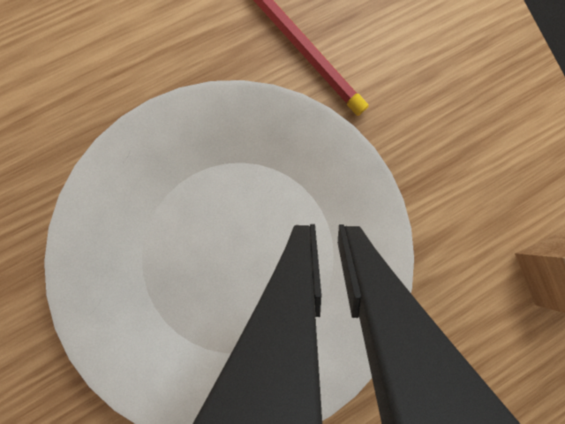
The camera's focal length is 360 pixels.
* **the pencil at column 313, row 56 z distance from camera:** 20.3cm
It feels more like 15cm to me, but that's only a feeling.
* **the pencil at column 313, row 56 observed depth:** 20.3cm
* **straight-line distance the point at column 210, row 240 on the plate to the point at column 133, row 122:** 7.1cm
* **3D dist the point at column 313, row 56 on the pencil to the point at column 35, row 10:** 15.2cm
